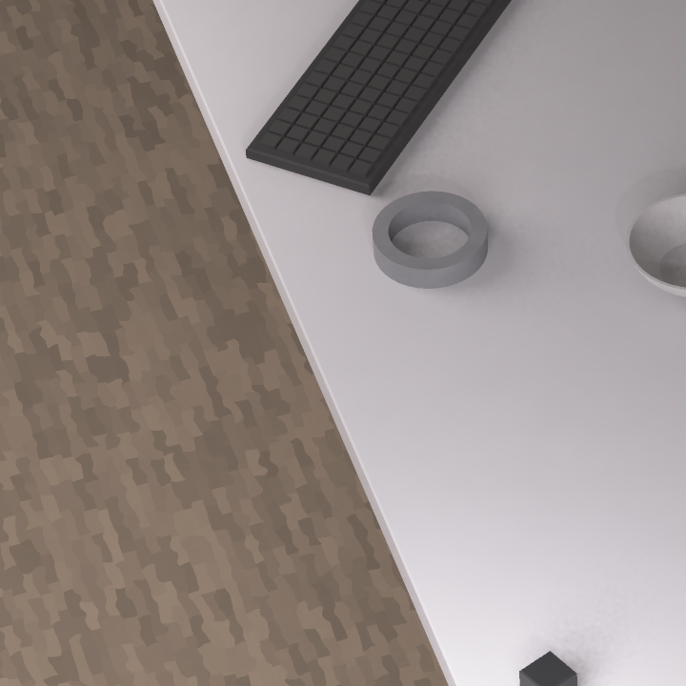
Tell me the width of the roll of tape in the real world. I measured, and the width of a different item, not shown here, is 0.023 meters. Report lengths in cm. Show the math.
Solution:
Distance from the camera ~ 441.8 cm
Edge pixels: (373, 239), (487, 239)
Span in pixels = 487 - 373 = 114 px
Focal length ~ 4830 px
Actual span = distance from the camera * span in pixels / focal length = 441.8 * 114 / 4830 = 10.4 cm
